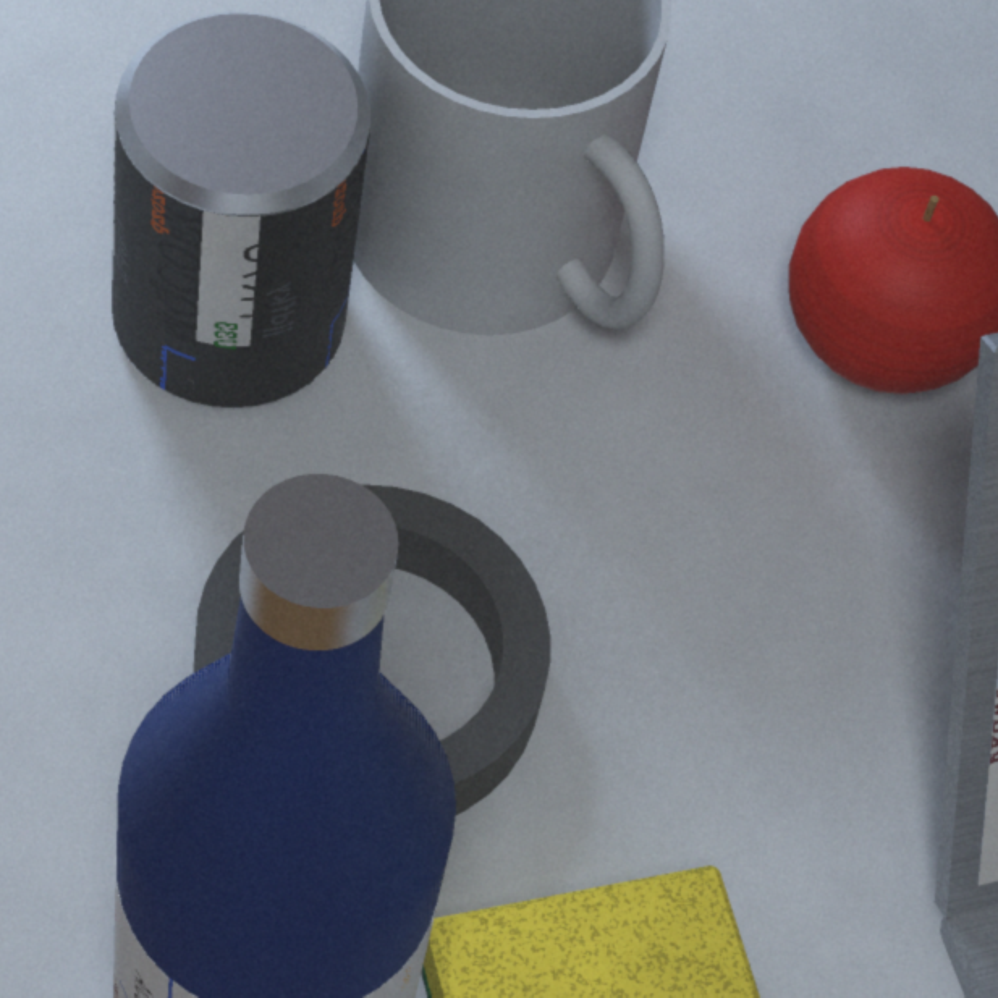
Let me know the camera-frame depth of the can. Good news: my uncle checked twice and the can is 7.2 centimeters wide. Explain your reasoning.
True size ≈ 7.2 cm (given)
Edges: (114, 208), (358, 211)
Size in pixels = sqrt((358 - 114)^2 + (211 - 208)^2) = 244 px
Focal length ≈ 3100 px
Distance from the camera = focal length * true size / size in pixels = 3100 * 7.2 / 244 = 91.5 cm
